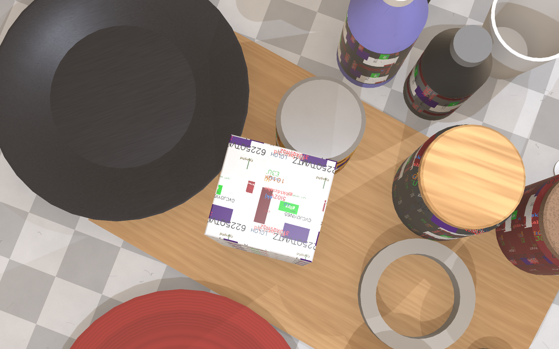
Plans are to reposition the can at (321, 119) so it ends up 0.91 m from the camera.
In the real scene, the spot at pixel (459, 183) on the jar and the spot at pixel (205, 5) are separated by 0.3 m, point to point.
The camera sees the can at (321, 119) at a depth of 0.647 m.
